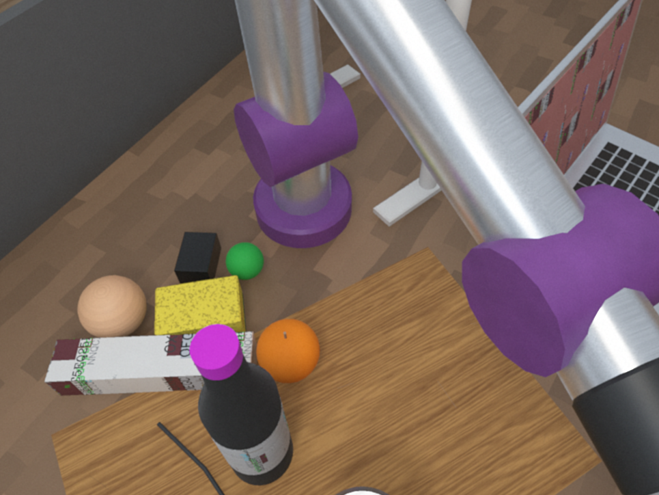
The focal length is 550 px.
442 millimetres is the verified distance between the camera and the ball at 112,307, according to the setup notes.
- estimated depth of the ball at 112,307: 442 millimetres.
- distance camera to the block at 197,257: 494 millimetres.
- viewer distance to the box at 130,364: 432 millimetres.
